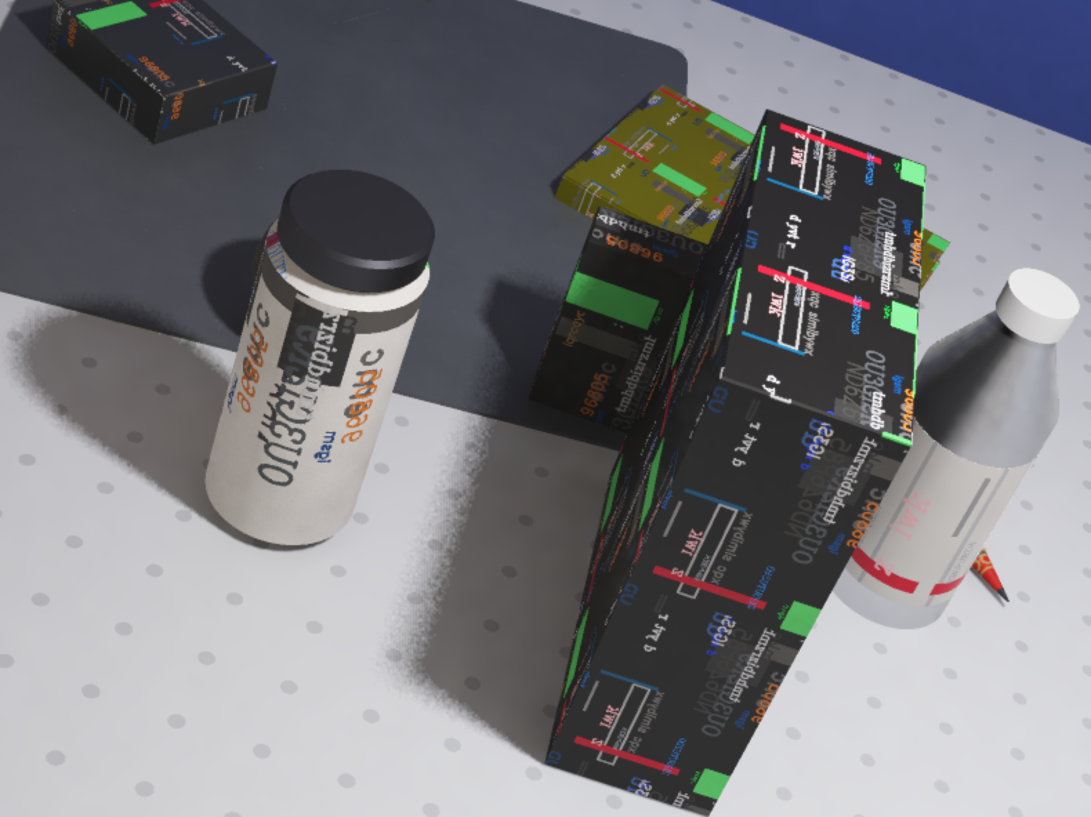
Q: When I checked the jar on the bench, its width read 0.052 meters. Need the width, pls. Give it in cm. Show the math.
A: Physical size = 5.2 cm (as stated)
There's nothing to calculate: the width is 5.2 cm.
